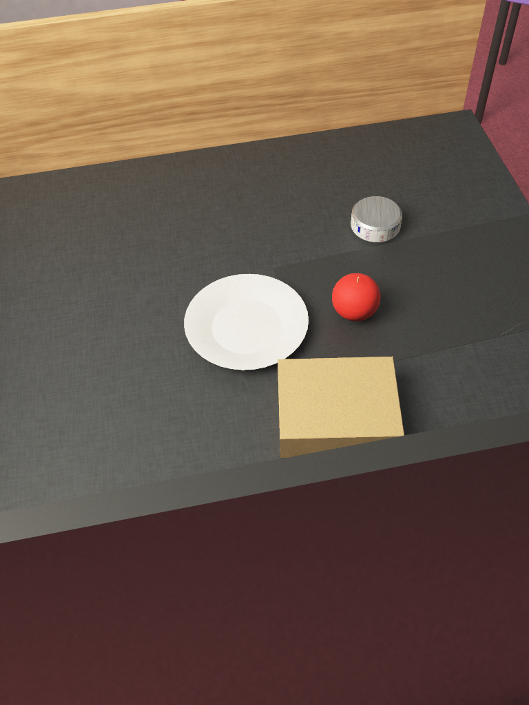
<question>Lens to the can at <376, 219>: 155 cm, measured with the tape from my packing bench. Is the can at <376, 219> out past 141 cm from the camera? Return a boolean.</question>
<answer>true</answer>
